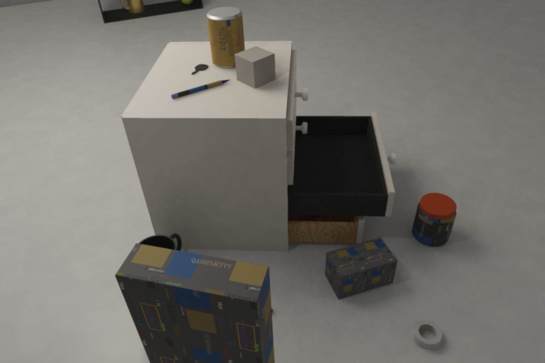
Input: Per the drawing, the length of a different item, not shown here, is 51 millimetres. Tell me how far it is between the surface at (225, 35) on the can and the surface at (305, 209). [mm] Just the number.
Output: 400
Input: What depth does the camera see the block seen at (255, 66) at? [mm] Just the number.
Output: 852
